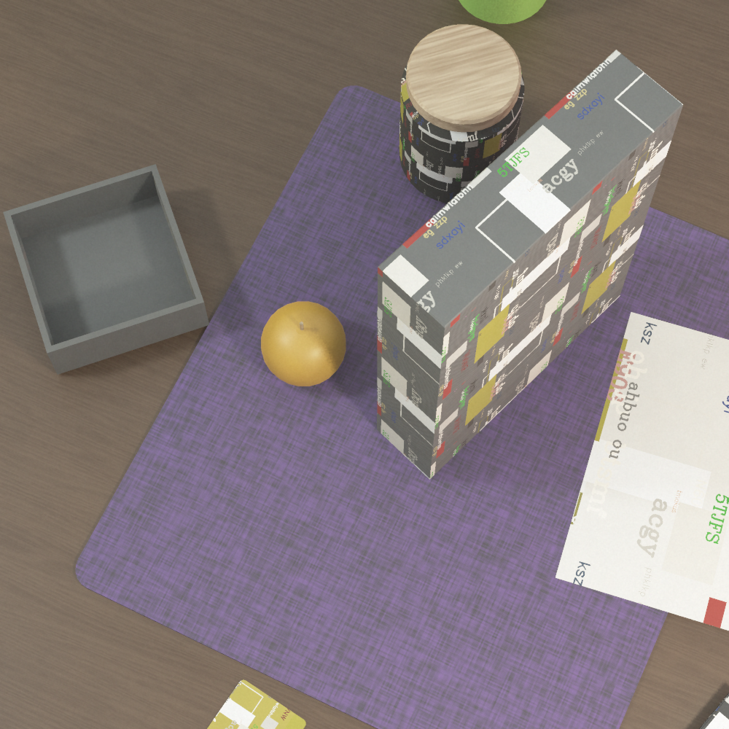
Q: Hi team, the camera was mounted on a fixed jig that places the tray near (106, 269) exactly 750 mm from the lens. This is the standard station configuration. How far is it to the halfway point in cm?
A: 37.5
